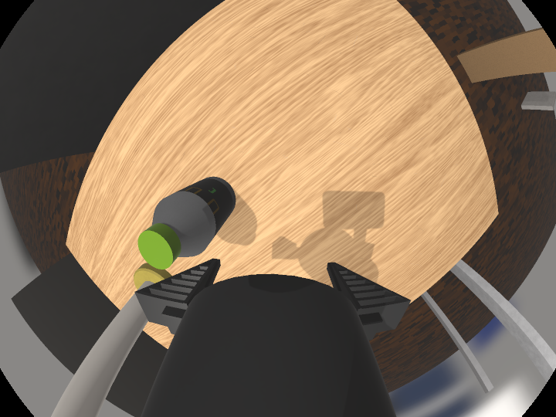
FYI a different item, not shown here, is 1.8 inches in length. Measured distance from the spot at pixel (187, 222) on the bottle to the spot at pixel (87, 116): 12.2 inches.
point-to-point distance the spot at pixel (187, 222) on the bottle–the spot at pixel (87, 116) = 12.2 inches
